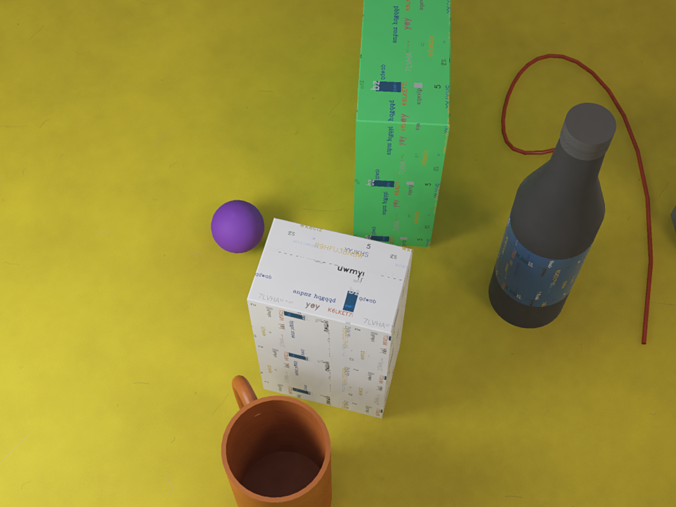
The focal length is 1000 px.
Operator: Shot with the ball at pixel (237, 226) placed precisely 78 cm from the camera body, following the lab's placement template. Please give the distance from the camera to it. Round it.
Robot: 78 cm.
